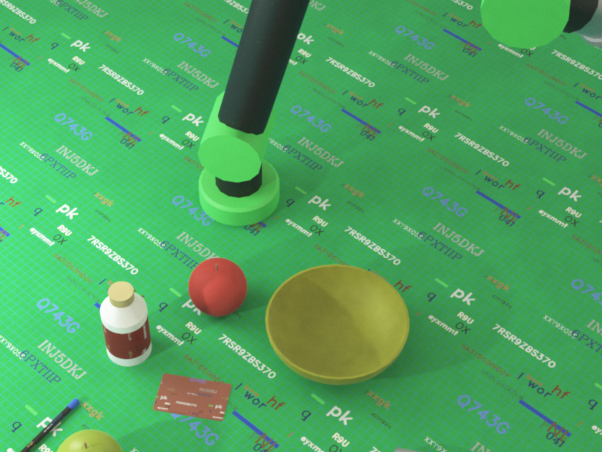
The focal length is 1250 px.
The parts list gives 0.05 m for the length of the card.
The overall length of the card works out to 0.05 m.
